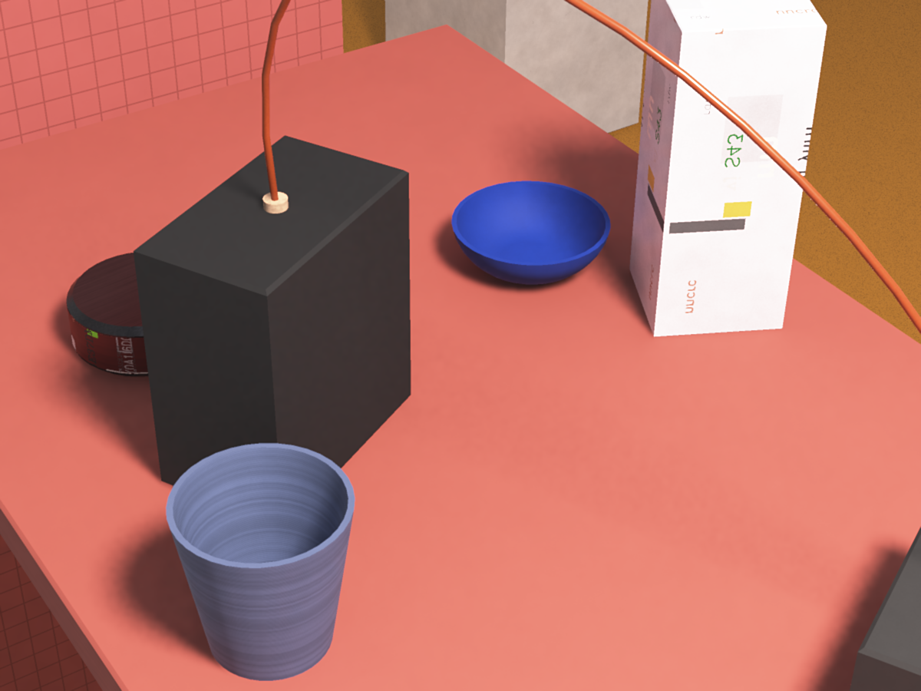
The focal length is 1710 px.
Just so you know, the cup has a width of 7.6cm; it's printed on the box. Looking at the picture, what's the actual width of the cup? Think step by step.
Actual size = 7.6 cm (as stated)
Answer: 7.6 cm
